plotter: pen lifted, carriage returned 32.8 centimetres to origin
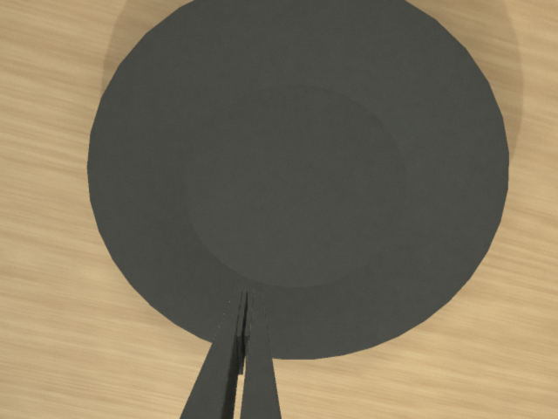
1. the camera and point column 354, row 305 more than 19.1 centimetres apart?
yep
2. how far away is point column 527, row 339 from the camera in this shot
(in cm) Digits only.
26.9
